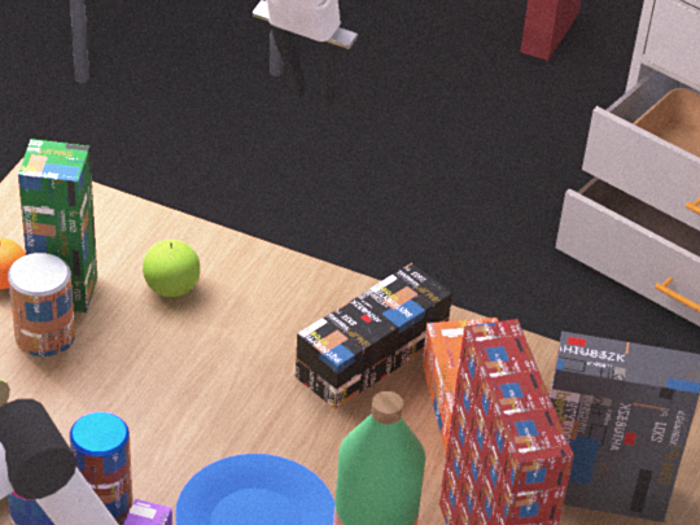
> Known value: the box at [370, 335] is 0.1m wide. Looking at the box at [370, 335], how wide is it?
The width of the box at [370, 335] is 0.1m.
